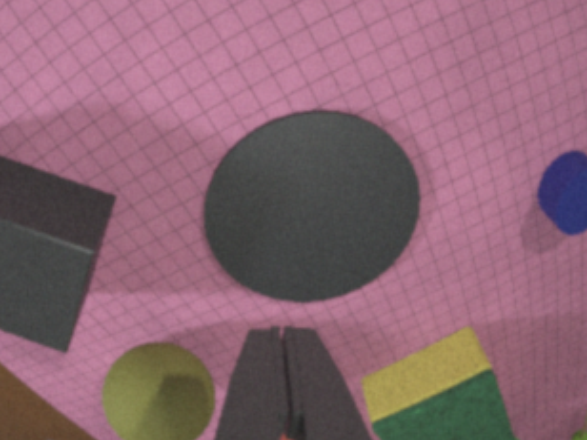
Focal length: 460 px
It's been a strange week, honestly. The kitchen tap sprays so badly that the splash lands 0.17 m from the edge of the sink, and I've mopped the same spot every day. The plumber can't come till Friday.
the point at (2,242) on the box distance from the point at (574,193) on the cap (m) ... 0.236
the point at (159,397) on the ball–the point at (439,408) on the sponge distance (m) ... 0.144
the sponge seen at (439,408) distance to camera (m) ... 0.224
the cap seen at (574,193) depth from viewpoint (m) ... 0.185
